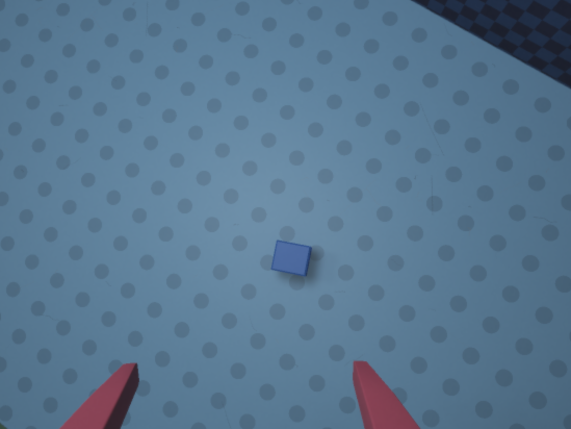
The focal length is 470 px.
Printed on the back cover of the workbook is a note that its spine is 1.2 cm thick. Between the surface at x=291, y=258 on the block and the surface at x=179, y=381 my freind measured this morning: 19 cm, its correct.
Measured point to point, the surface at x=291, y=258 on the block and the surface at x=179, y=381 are 19 cm apart.
